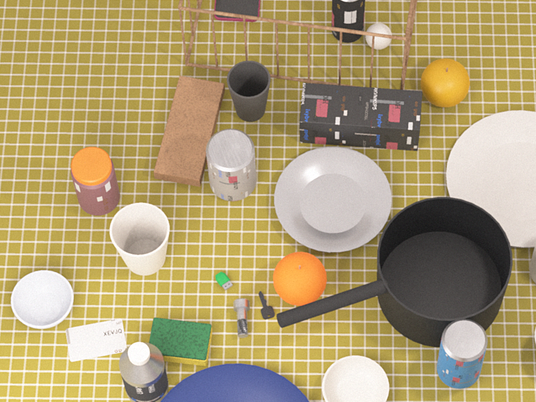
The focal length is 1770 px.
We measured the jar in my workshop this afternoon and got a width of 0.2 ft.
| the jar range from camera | 8.3 ft |
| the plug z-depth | 8.4 ft |
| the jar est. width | 0.2 ft |
